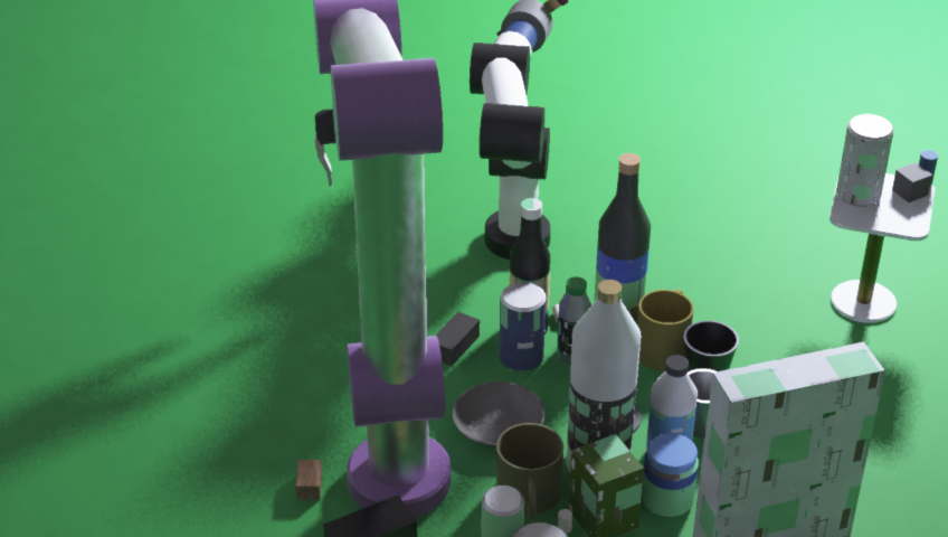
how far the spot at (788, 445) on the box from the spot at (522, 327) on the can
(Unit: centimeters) 48cm.
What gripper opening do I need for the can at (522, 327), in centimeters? 6cm.
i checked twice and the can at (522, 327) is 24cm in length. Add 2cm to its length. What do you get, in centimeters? 26cm.
